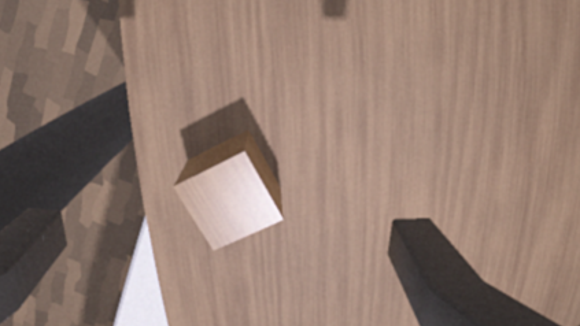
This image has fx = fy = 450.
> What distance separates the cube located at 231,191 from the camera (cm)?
18.2 centimetres
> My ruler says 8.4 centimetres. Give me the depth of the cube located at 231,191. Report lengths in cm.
8.4 centimetres
